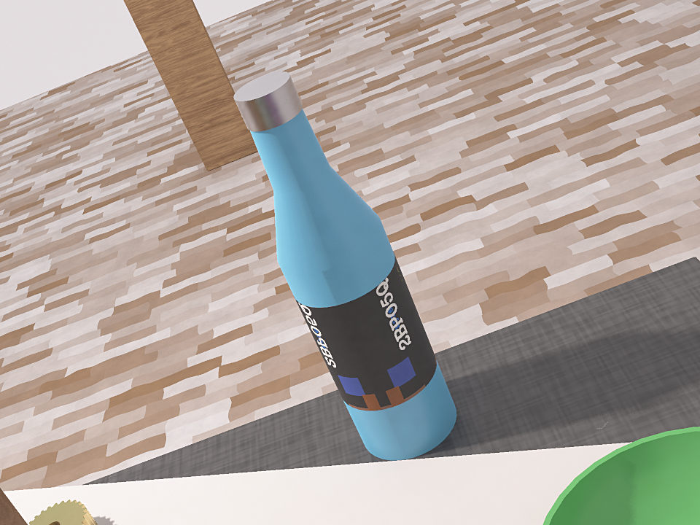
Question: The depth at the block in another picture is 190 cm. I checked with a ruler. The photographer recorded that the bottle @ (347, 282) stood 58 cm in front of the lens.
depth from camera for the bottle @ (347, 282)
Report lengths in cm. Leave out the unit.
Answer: 58

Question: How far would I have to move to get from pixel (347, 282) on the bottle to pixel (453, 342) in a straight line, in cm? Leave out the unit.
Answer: 171.1

